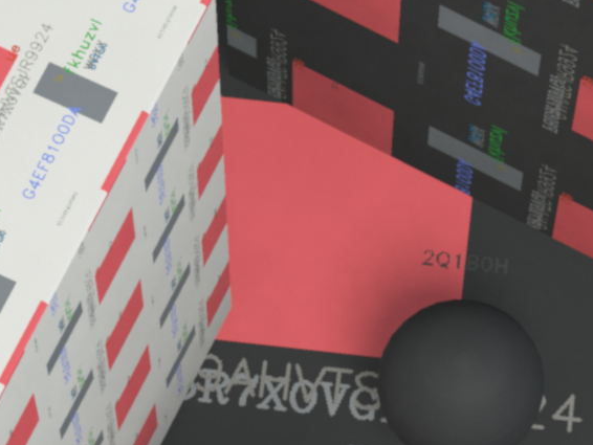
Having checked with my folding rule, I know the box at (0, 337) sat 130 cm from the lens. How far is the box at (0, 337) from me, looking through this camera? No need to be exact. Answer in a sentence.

It's 130 cm, as stated.

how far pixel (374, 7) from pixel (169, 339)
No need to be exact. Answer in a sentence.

I get 16 cm.

